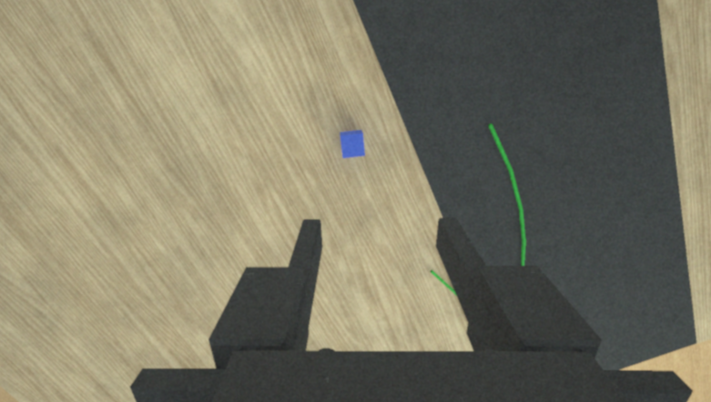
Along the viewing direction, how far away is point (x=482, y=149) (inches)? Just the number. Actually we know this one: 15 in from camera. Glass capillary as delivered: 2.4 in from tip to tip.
15

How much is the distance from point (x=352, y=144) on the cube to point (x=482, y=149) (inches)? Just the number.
5.9

